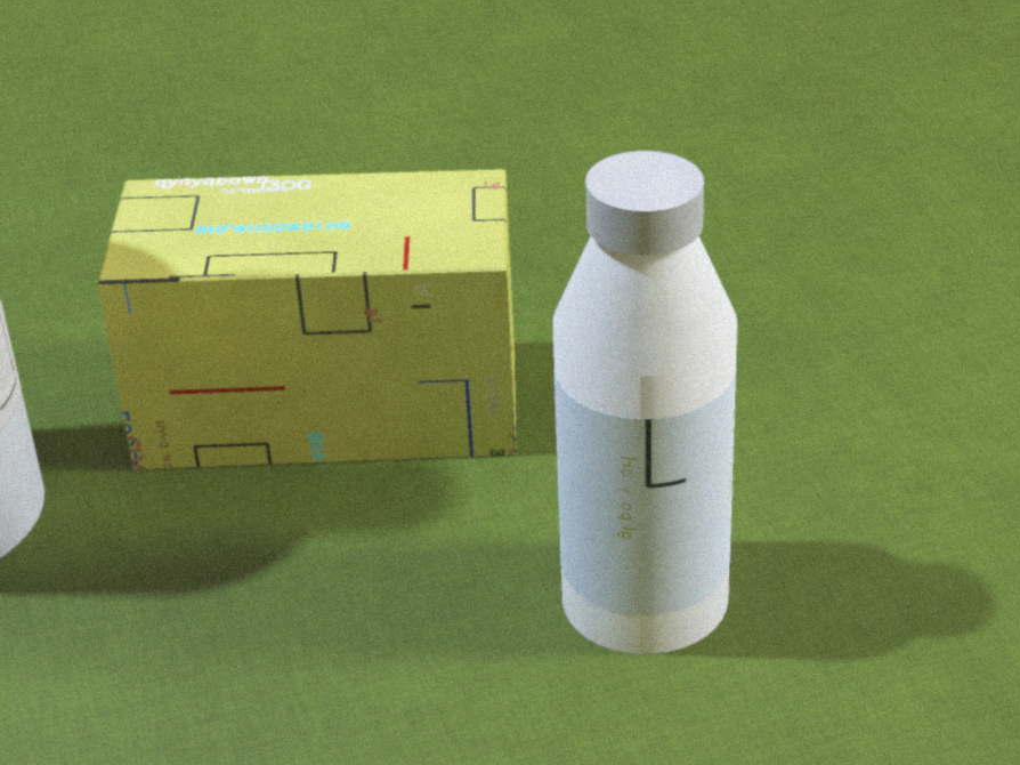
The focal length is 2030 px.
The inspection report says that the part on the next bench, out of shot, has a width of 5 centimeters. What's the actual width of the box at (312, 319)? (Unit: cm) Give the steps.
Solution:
Distance ≈ 61.8 cm
Edges: (105, 326), (511, 310)
Apparent size = √((511 - 105)² + (326 - 310)²) = 406 px
Real size = distance × apparent size / focal length = 61.8 × 406 / 2030 = 12.4 cm
